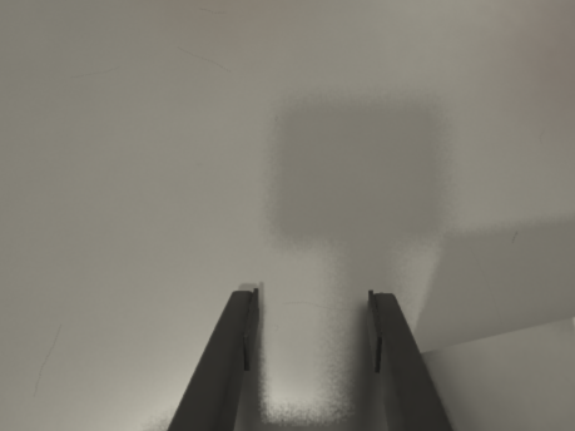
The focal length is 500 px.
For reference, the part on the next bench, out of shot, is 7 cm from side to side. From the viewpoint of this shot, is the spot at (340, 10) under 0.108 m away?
no
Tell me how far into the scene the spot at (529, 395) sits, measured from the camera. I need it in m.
0.063 m
